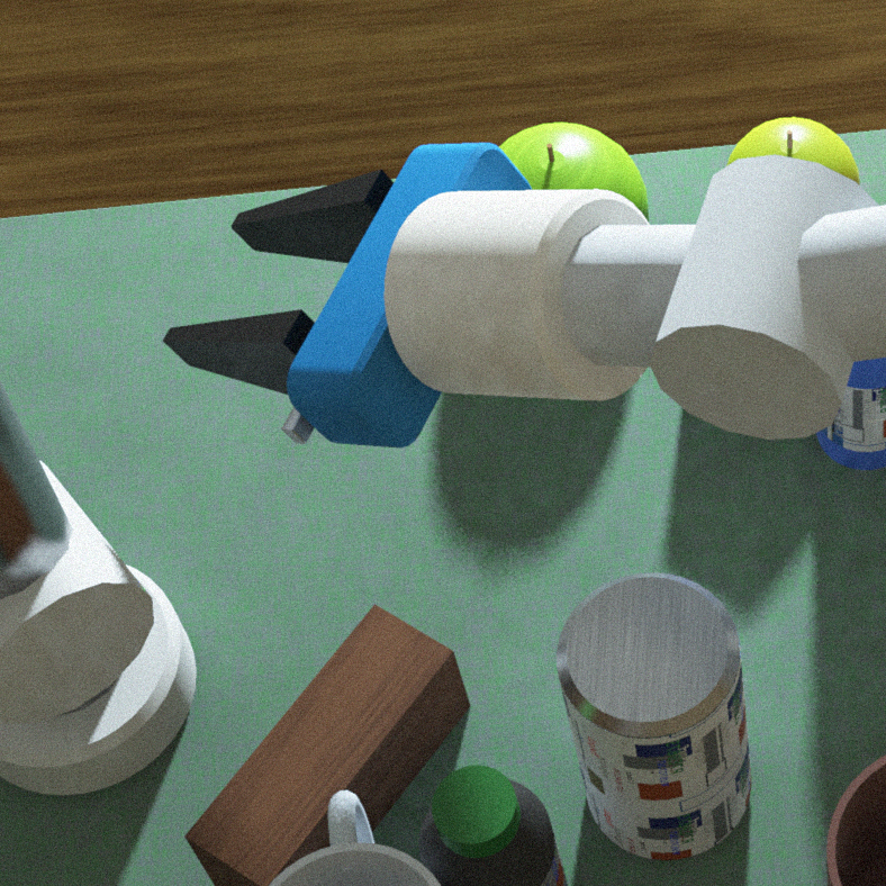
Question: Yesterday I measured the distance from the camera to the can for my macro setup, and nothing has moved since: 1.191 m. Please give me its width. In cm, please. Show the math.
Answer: Distance from the camera: about 119.1 cm (given)
Opposite edges: (572, 736), (743, 696)
Size in pixels = sqrt((743 - 572)^2 + (736 - 696)^2) = 176 px
Focal length: about 2390 px
Physical size = distance from the camera * size in pixels / focal length = 119.1 * 176 / 2390 = 8.8 cm
